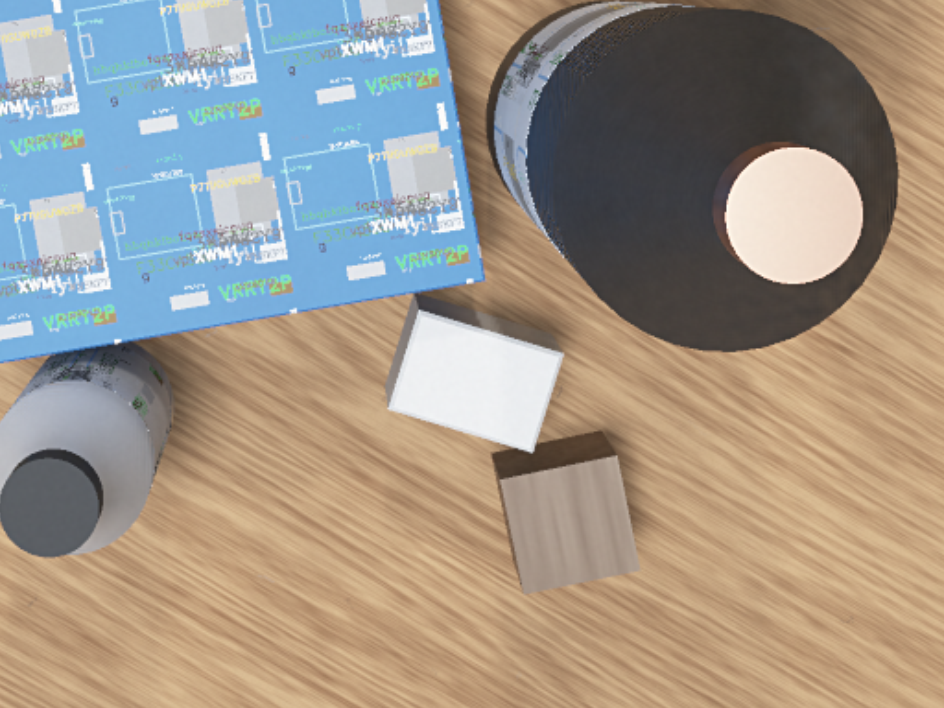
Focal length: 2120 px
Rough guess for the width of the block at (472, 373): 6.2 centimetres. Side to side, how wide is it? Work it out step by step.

Distance from the camera ≈ 73.5 cm
Opposite edges: (397, 349), (549, 395)
Apparent span = √((549 - 397)² + (395 - 349)²) = 159 px
Physical span = distance from the camera × apparent span / focal length = 73.5 × 159 / 2120 = 5.5 cm
